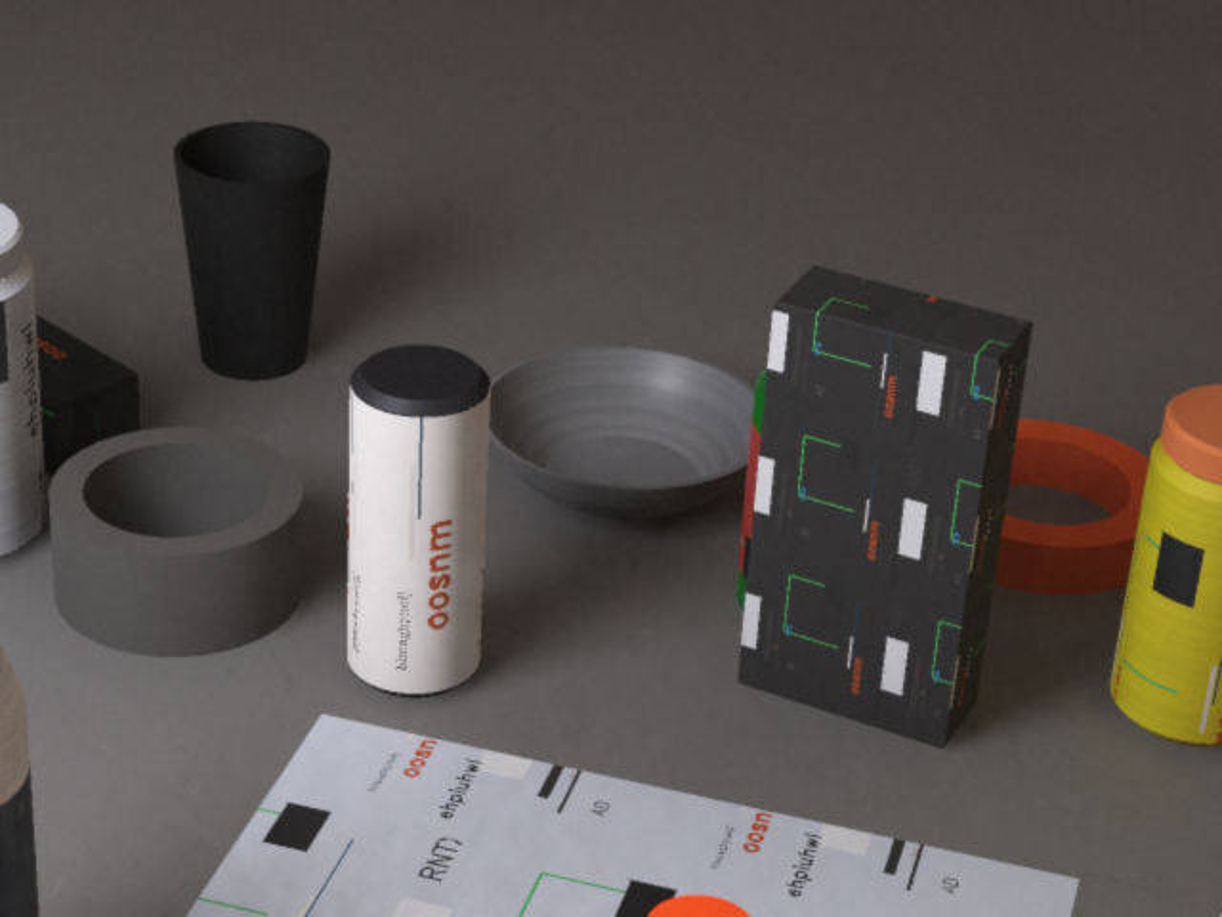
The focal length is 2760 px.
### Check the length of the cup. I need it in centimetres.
Estimated 12 centimetres.

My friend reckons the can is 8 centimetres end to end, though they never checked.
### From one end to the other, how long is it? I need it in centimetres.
Around 14 centimetres long.

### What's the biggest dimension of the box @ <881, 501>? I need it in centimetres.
Probably 18 centimetres.

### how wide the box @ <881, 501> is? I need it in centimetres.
I'd say 9 centimetres.

